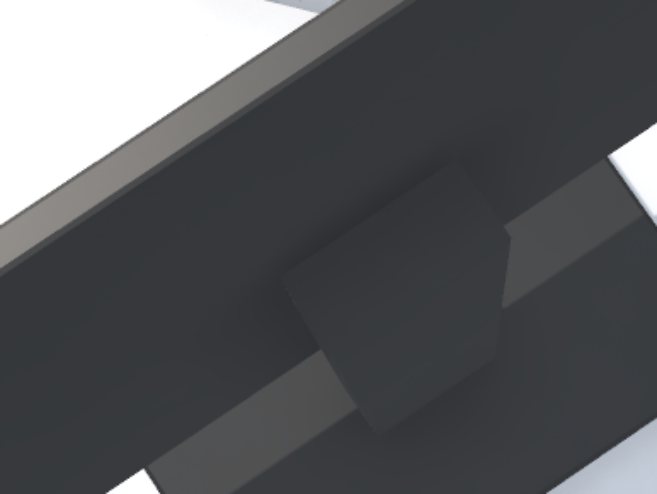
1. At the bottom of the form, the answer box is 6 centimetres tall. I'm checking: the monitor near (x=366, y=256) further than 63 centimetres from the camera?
Nope
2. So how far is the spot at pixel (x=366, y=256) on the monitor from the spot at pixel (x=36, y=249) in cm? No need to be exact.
~16 centimetres
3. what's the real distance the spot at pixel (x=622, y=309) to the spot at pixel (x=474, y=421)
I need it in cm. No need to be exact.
My estimate is 7 centimetres.
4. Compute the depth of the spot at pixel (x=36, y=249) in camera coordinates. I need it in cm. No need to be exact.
I'd say 36 centimetres.
